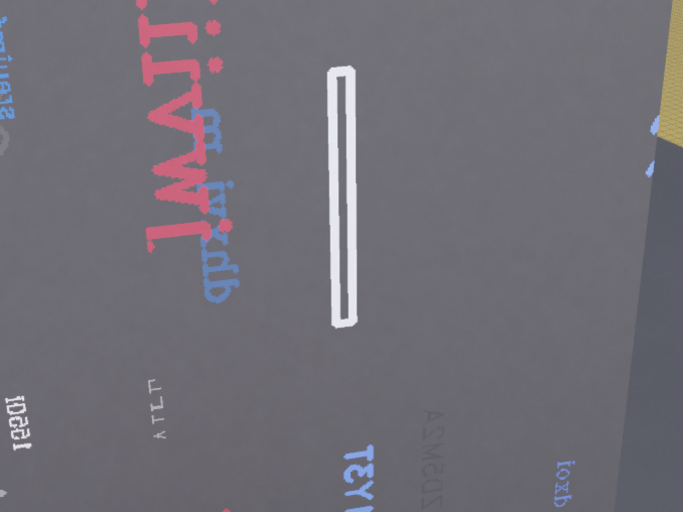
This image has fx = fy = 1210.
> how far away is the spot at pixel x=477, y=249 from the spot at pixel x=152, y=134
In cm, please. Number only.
6.5
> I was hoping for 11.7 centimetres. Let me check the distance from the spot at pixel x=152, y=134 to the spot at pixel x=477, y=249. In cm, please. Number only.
6.5
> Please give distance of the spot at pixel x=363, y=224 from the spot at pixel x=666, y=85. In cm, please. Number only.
360.9
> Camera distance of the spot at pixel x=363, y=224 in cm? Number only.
21.9
